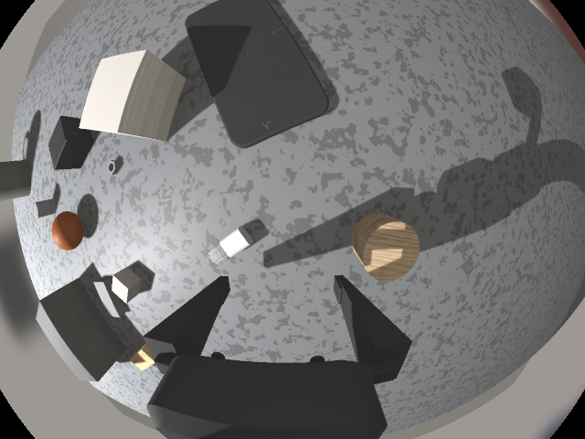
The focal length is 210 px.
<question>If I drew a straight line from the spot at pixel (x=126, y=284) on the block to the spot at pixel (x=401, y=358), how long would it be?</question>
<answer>22.8 cm</answer>
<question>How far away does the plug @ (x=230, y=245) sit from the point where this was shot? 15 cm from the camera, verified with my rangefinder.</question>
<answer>15 cm</answer>
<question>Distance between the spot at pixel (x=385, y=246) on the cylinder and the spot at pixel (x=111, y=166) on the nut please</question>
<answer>25 cm</answer>
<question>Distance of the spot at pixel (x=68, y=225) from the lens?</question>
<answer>13.6 cm</answer>
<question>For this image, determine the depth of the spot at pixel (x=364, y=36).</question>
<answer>12.2 cm</answer>
